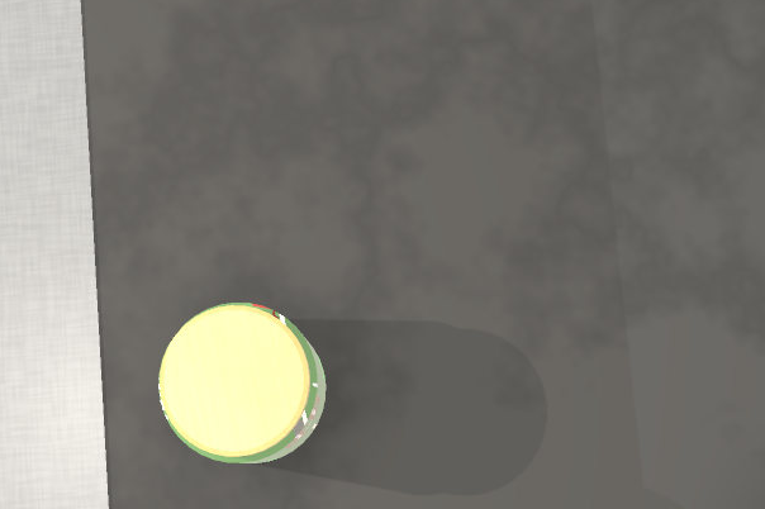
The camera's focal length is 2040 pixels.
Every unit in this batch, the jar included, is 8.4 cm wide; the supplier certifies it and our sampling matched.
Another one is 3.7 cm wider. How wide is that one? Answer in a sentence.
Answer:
It works out to 12.1 cm.
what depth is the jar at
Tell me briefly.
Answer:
100.1 cm from the camera.
